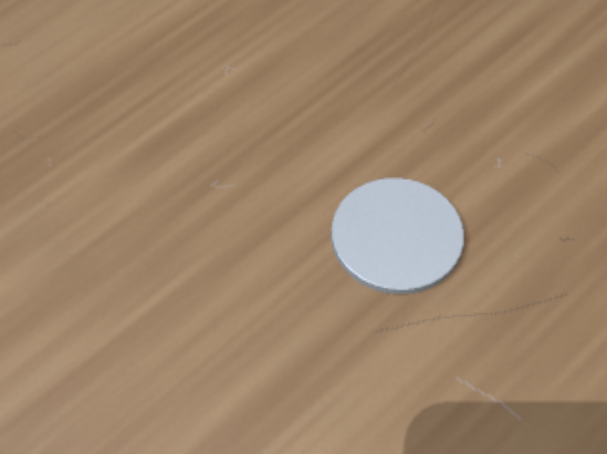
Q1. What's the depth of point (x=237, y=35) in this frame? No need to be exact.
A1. Close to 7 inches.

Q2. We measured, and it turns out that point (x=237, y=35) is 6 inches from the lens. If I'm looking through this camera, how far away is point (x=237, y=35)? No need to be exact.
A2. No need to estimate: it's 6 inches.

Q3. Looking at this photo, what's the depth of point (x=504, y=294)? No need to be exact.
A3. The camera is 5 inches from point (x=504, y=294).

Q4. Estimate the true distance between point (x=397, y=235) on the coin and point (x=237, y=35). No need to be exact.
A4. 2 inches

